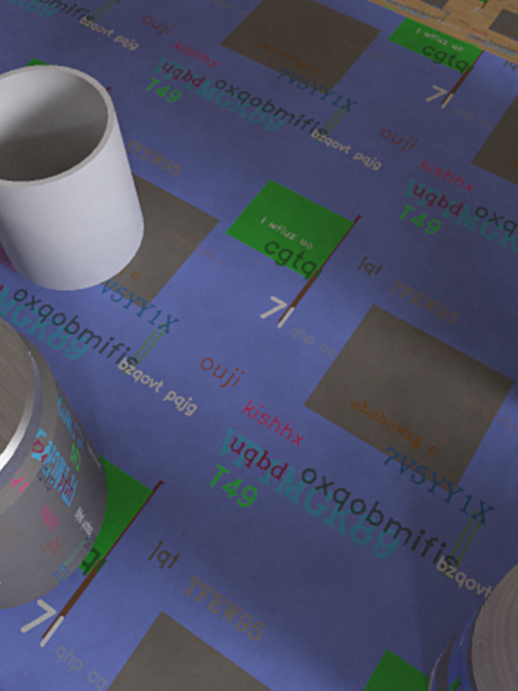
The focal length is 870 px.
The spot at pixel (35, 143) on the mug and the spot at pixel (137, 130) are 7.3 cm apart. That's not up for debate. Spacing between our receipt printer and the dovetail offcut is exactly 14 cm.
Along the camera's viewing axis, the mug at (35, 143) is 46.1 cm out.
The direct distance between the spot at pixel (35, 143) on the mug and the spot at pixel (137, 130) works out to 7.3 cm.
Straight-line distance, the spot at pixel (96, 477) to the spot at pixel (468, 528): 16.6 cm.
